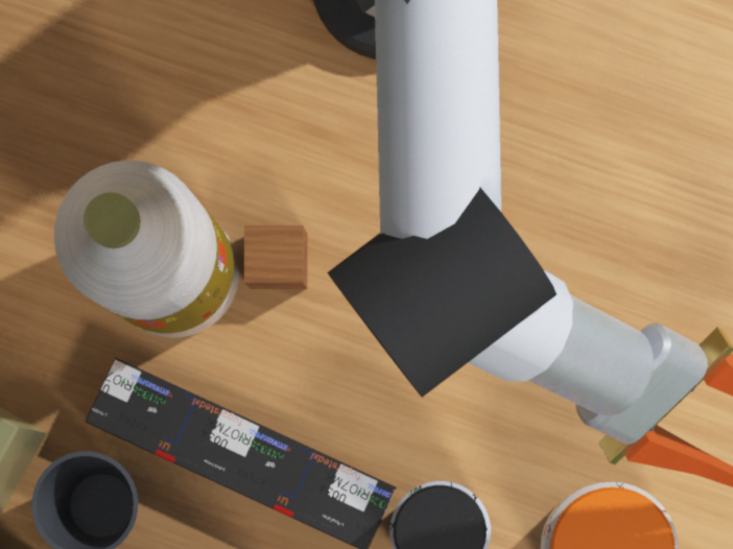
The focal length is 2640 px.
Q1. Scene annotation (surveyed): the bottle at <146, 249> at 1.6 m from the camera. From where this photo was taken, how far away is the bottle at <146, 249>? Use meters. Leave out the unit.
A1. 1.6

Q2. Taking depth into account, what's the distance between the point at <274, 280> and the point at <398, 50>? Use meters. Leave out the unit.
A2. 0.4

